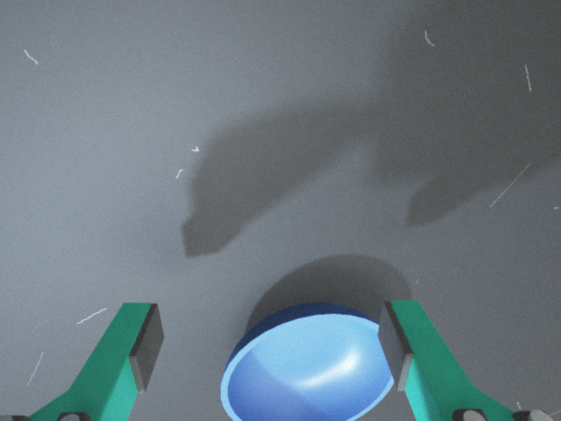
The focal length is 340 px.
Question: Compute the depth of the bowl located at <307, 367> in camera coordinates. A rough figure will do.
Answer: 18 centimetres

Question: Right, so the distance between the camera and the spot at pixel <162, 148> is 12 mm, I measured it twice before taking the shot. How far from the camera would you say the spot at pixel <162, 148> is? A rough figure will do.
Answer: I think there's been a mix-up: it looks like 12 centimetres, not 12 mm.

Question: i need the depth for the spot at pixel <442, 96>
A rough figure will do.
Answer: 13 centimetres

